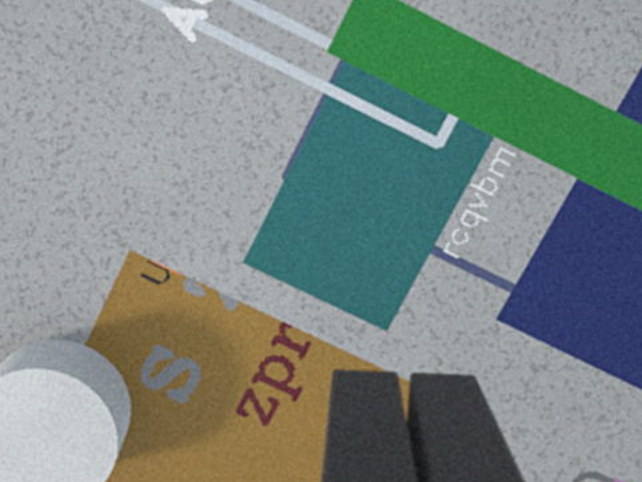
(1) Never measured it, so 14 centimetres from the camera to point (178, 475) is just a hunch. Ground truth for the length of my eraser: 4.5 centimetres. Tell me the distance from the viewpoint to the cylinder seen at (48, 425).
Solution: Seen from the camera, the cylinder seen at (48, 425) lies at a depth of 26.6 centimetres.
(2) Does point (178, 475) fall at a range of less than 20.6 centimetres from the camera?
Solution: no
